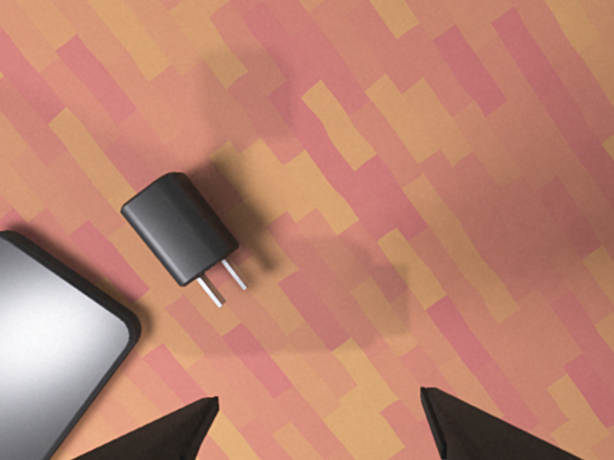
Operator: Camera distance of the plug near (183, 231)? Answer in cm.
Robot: roughly 16 cm
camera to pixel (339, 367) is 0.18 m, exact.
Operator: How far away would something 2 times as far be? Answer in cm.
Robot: 36 cm
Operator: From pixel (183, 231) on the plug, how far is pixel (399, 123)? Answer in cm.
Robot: roughly 9.6 cm
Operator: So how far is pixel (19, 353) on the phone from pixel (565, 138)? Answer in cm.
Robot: roughly 24.6 cm
